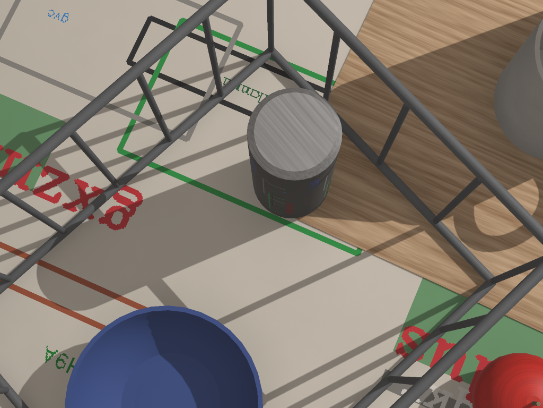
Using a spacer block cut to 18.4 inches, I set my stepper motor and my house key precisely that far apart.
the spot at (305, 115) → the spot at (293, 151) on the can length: 0.8 inches
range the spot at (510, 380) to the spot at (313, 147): 7.7 inches
